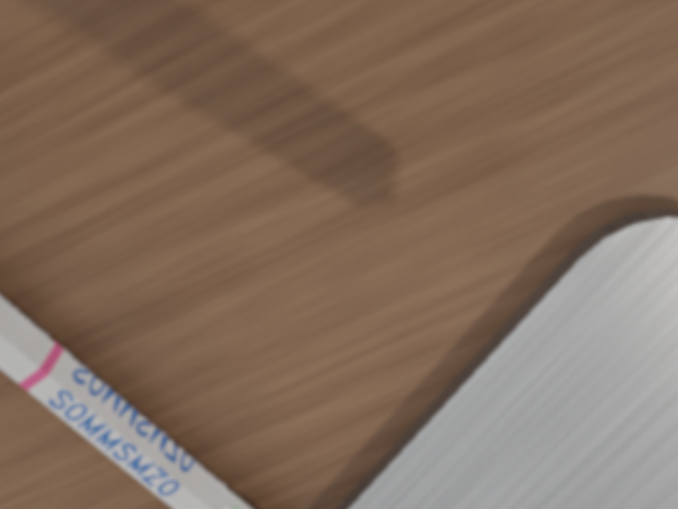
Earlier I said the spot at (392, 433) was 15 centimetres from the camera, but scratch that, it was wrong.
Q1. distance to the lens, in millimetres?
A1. 133 mm

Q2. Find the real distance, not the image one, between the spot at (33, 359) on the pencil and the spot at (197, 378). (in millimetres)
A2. 23 mm

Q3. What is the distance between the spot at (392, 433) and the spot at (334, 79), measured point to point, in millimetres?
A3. 55 mm

